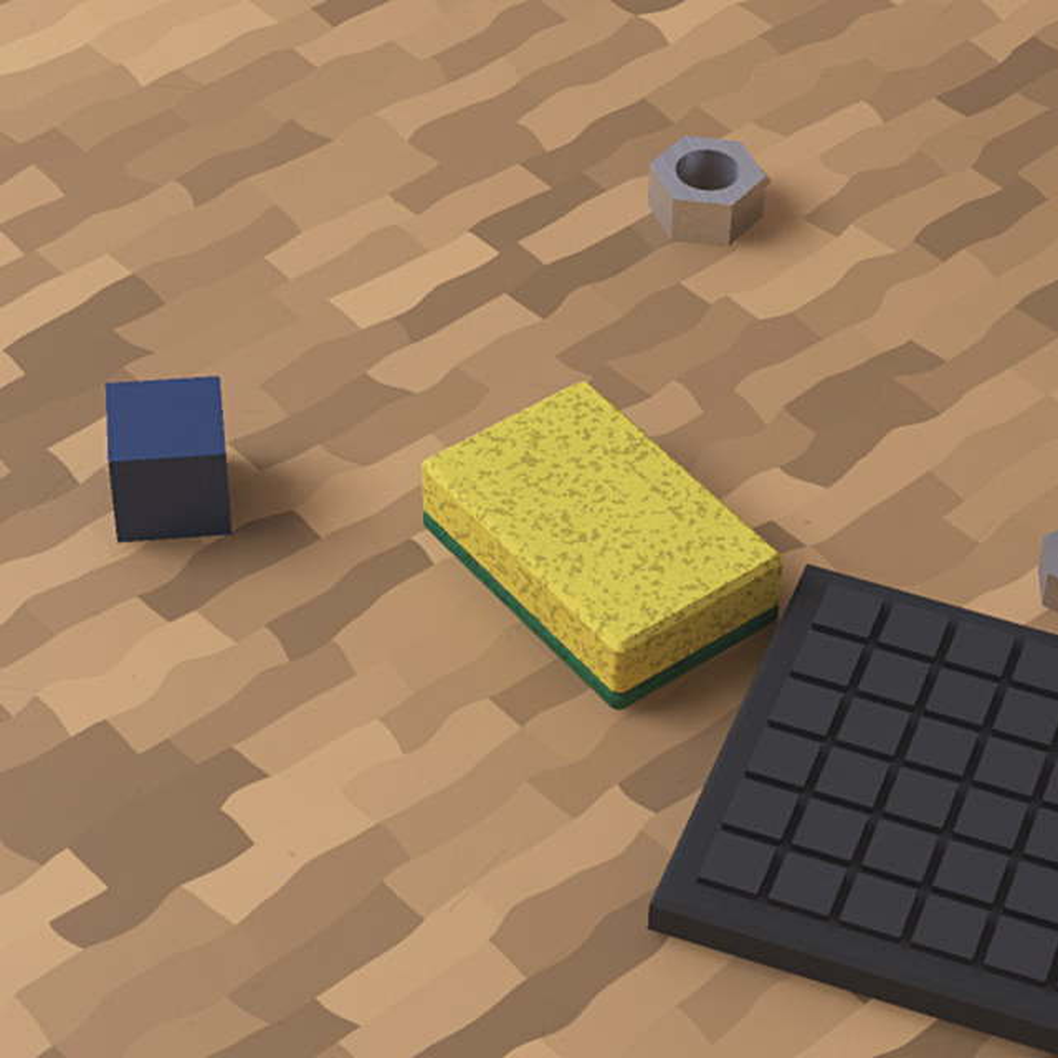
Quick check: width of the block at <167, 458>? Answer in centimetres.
Close to 3.2 cm.

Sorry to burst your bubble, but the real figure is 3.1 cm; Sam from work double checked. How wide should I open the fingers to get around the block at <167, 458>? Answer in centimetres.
Based on your figure, 3.1 cm.

